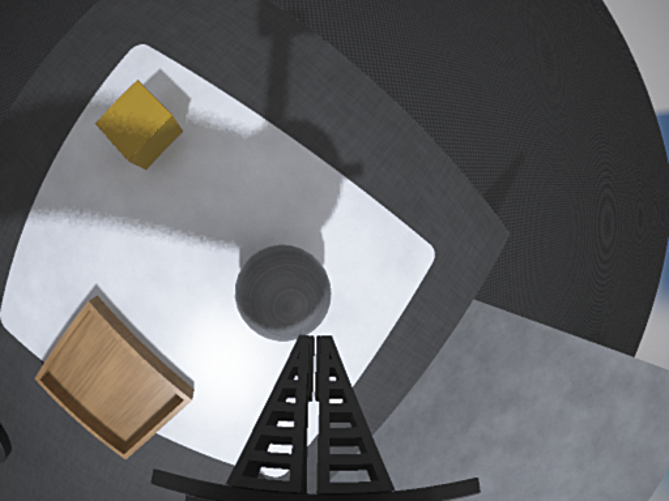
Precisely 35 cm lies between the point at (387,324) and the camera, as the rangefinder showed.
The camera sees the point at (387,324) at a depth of 35 cm.
